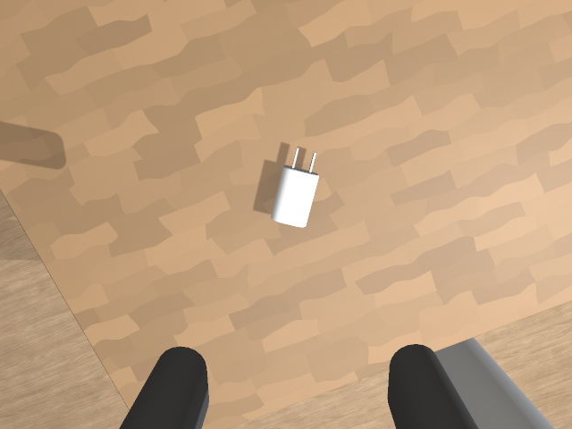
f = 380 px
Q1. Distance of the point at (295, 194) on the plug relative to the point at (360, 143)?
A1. It comes to 0.064 meters.

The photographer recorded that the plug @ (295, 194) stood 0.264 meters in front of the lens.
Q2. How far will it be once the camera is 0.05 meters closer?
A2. That comes to 0.214 meters.

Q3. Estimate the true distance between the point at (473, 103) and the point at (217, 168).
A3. It comes to 0.191 meters.

